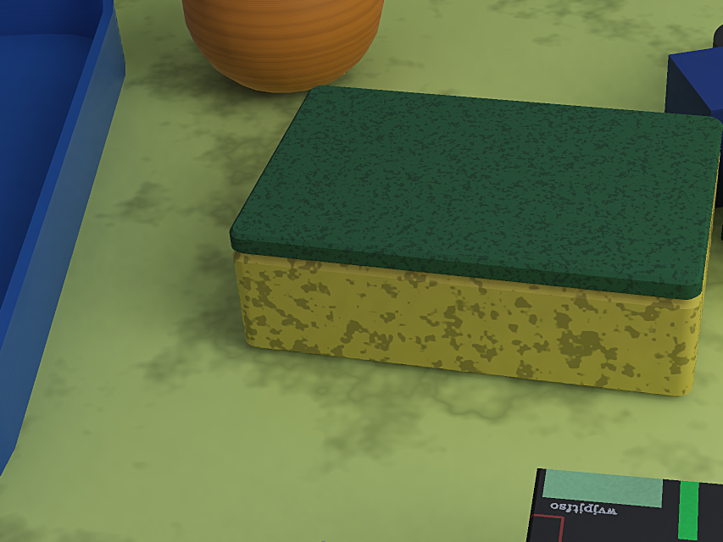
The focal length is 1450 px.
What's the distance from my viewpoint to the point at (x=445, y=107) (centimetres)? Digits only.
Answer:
39.4
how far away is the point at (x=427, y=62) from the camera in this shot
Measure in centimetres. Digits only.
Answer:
49.1
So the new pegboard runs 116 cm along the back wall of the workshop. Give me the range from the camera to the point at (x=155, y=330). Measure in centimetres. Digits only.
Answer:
38.5
